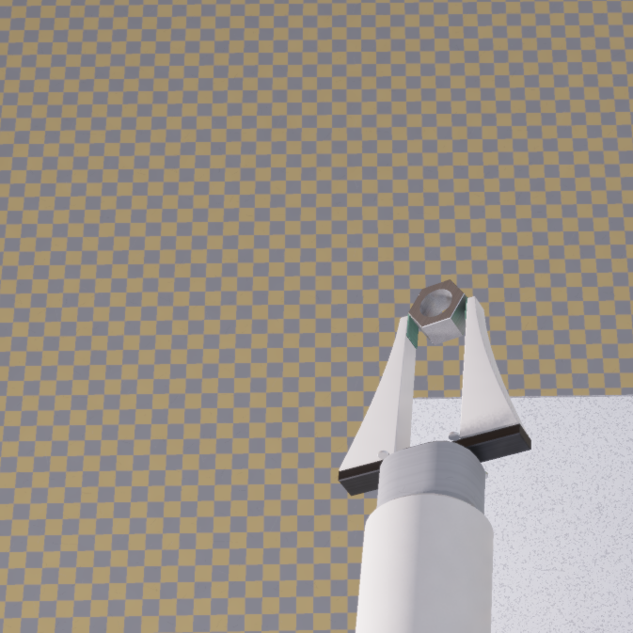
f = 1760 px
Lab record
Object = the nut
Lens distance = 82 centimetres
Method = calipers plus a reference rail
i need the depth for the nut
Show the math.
Distance from the camera ≈ 82.0 cm (from the question)
Answer: 82.0 cm
